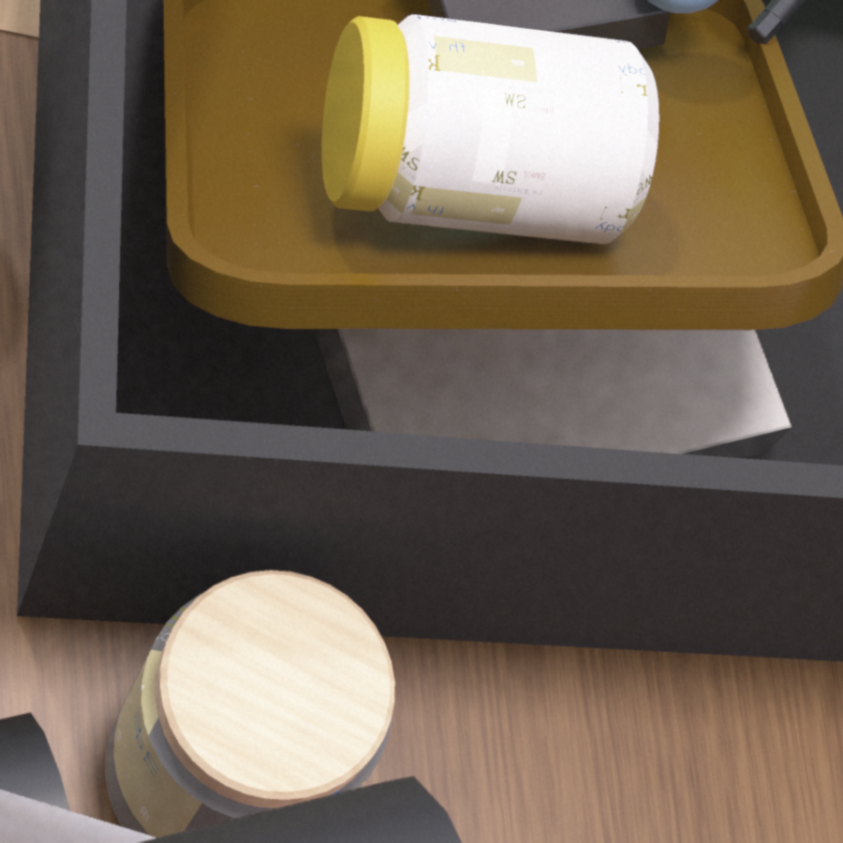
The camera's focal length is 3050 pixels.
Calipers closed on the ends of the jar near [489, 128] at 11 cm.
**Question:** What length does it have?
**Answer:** 11 cm

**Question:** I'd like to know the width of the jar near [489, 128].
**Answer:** 6.6 cm

